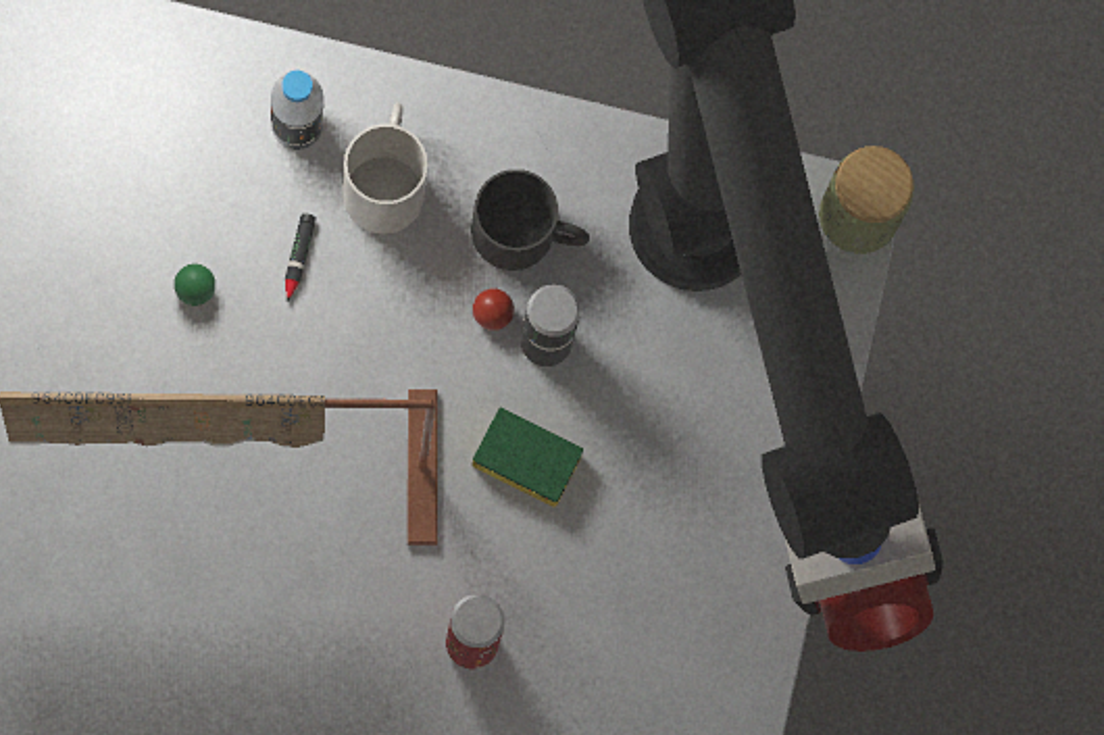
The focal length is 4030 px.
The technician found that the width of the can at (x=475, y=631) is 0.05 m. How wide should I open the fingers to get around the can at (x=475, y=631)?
0.05 m
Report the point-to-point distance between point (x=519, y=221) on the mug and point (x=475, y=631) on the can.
0.49 m
